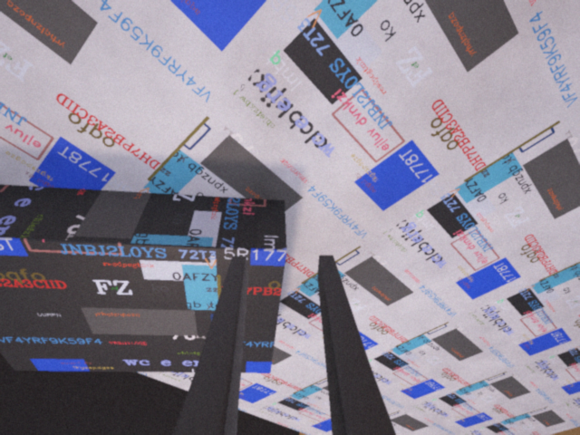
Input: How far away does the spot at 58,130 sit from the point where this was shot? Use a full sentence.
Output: The spot at 58,130 sits 23.6 cm from the camera.
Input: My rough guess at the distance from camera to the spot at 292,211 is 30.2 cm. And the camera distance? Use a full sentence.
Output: The camera sees the spot at 292,211 at a depth of 28.8 cm.
